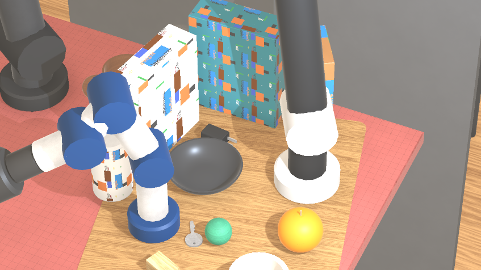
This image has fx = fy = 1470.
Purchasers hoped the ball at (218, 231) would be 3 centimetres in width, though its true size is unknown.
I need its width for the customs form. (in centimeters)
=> around 4 centimetres
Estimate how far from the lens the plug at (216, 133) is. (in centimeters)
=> around 247 centimetres
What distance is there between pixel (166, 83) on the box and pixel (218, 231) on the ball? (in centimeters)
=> around 26 centimetres
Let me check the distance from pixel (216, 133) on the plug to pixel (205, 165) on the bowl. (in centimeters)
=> around 6 centimetres
